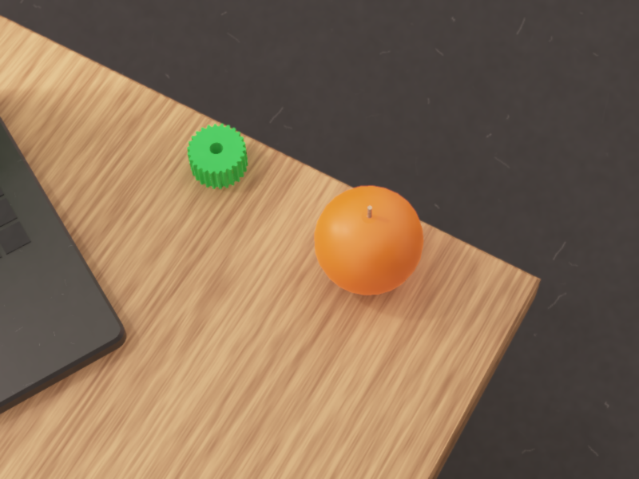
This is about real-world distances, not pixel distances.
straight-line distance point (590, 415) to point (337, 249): 76.7 cm
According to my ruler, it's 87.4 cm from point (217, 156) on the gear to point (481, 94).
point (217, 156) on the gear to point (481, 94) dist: 87.4 cm
